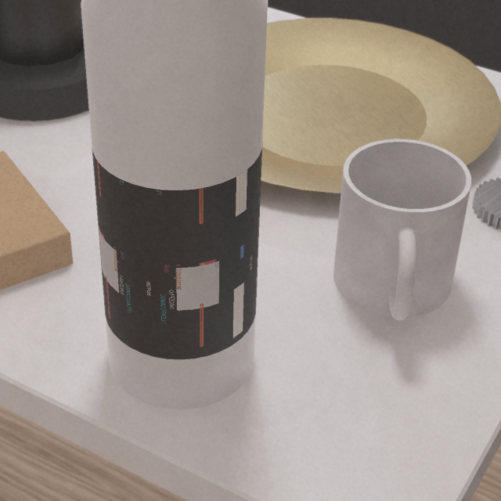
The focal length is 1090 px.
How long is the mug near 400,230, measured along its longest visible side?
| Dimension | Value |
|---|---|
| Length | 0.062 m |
0.062 m.
